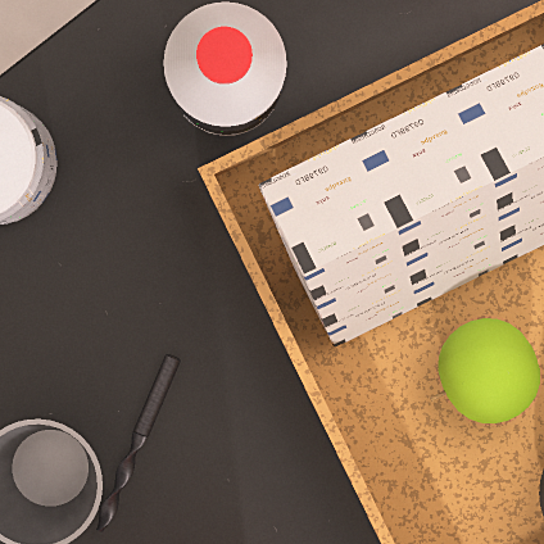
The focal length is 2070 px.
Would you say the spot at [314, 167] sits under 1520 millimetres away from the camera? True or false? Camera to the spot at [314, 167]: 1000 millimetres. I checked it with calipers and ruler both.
true

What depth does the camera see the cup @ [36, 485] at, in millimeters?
1131 millimetres

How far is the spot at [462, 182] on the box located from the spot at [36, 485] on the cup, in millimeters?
307 millimetres

